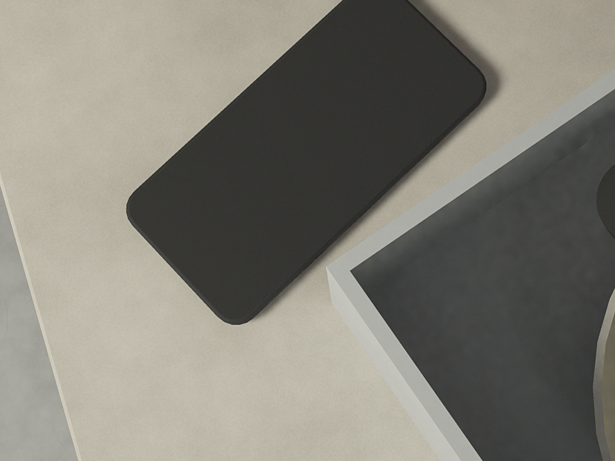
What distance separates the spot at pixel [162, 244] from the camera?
45.2 cm
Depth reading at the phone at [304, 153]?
45.6 cm
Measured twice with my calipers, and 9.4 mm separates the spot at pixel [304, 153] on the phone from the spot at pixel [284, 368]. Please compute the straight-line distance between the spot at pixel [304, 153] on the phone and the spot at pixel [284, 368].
9.4 mm can't be right. It looks like about 9.4 cm.
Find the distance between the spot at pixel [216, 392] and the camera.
44.8 cm
